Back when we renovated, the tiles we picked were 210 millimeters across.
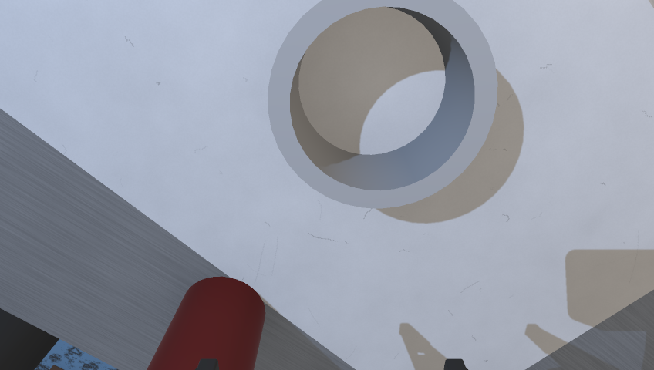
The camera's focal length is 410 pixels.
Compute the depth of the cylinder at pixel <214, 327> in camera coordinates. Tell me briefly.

Roughly 223 millimeters.

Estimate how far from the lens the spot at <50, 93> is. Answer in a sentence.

I'd estimate 217 millimeters.

